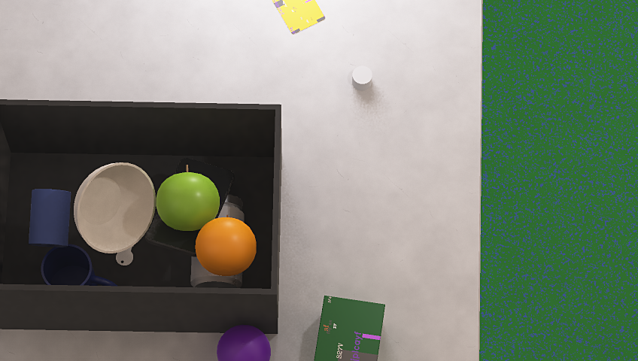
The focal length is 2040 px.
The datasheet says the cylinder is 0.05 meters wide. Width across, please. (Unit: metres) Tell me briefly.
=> From what you told me, 0.05 meters.
